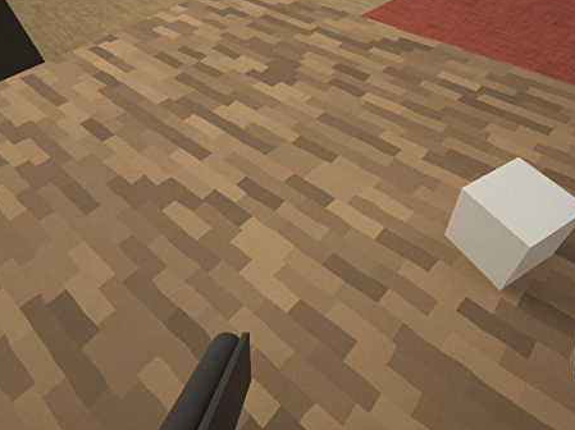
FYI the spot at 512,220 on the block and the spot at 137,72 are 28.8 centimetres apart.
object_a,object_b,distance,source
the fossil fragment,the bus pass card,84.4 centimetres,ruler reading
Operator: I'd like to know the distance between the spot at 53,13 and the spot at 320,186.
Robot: 301.1 centimetres
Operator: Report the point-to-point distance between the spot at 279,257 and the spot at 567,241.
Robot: I get 14.2 centimetres.
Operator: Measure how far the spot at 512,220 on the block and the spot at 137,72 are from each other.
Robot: It's 28.8 centimetres.
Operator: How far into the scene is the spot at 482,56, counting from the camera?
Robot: 28 centimetres.
